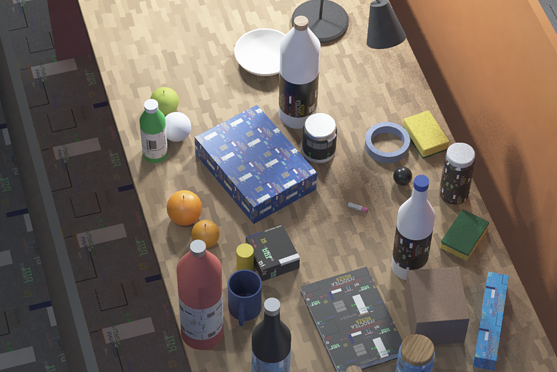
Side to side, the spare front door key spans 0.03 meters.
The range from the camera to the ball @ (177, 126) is 3.38 meters.
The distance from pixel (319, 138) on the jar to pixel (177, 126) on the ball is 0.32 meters.
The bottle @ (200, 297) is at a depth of 2.95 meters.
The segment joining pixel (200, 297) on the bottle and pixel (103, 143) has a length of 1.75 meters.
